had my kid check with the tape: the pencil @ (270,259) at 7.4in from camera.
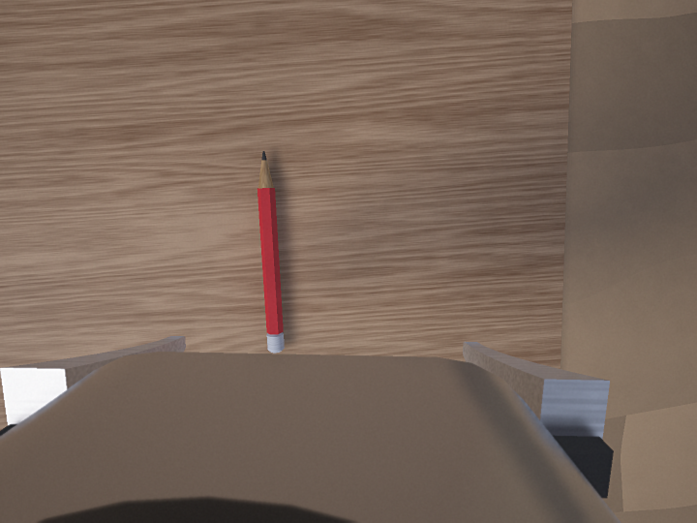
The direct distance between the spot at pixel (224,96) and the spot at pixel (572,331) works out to 7.7in.
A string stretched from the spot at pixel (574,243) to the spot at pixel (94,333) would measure 9in.
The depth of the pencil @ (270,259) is 7.4in.
